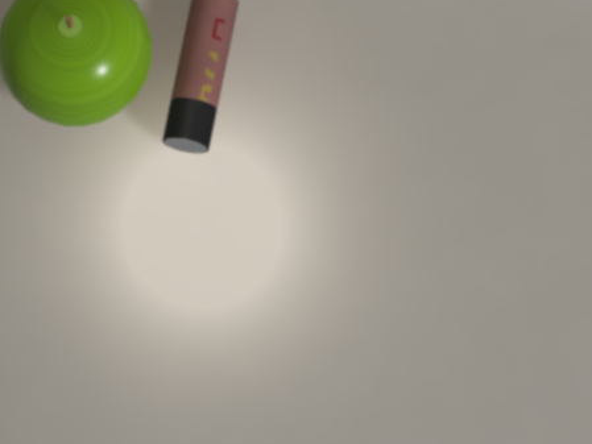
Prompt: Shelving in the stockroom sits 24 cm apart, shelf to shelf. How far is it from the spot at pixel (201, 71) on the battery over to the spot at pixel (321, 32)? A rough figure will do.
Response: roughly 6 cm

